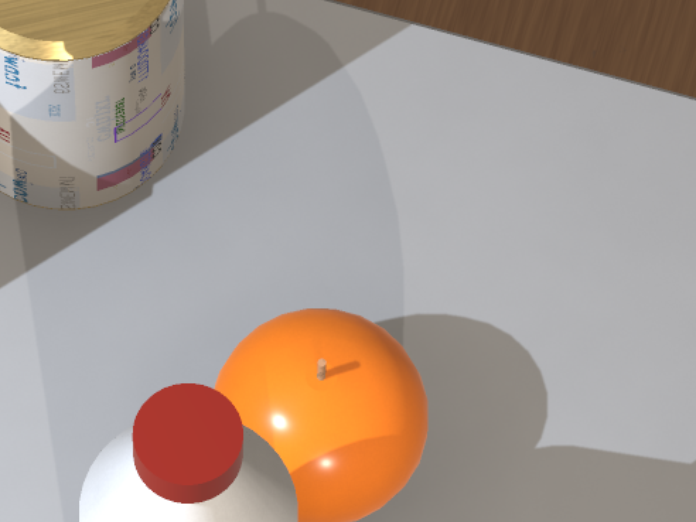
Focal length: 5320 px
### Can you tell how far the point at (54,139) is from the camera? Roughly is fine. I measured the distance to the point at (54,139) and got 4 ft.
4 ft.

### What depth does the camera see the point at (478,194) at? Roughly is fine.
4 ft.

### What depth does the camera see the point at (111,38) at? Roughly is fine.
4 ft.

